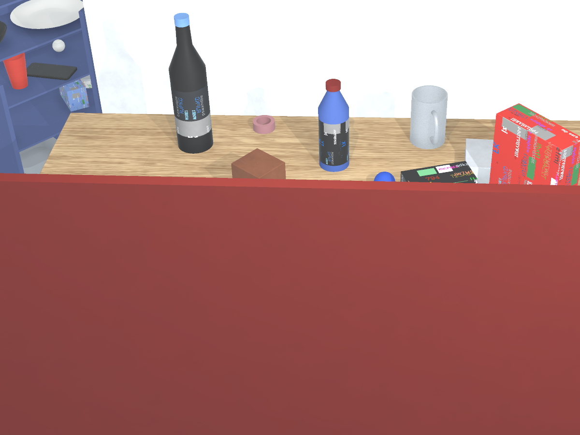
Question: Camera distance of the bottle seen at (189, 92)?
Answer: 2.04 metres

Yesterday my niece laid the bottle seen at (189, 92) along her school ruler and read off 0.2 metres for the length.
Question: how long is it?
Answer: 0.2 metres

